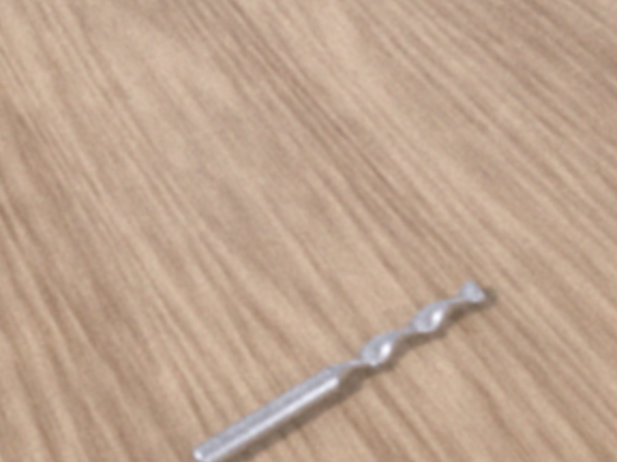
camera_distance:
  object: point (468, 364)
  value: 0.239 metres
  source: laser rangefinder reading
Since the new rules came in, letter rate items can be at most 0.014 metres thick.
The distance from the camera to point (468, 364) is 0.239 metres.
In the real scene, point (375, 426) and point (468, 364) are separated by 0.025 metres, point to point.
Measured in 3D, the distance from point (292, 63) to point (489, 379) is 0.121 metres.
